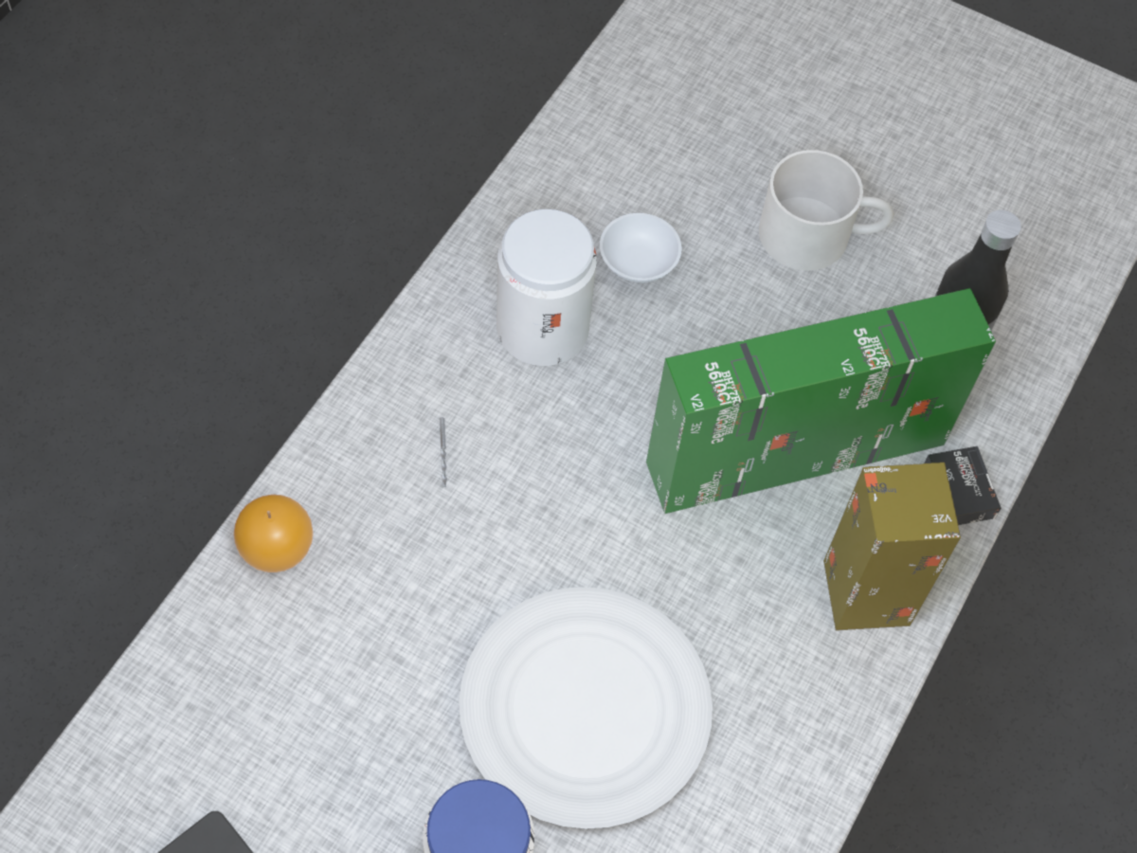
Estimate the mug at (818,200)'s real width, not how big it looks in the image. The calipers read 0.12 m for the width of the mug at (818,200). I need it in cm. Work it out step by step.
Physical size ~ 12.0 cm (your figure)
There's nothing to calculate: the width is 12.0 cm.
